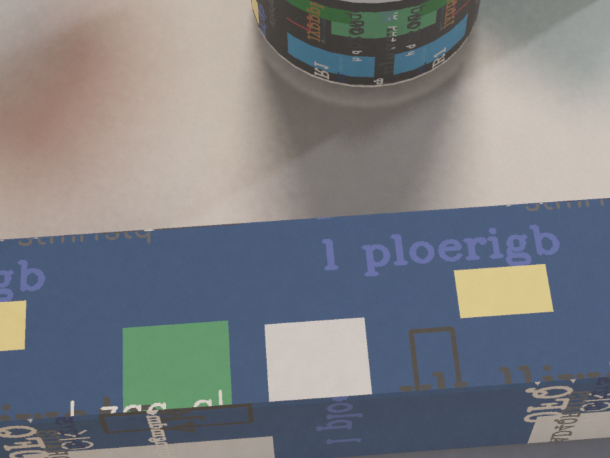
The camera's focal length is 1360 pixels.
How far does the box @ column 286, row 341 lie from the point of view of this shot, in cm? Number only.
30.3

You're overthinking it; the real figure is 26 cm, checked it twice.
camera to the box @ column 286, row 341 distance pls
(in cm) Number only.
26

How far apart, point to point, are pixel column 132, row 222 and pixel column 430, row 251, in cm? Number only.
7.7

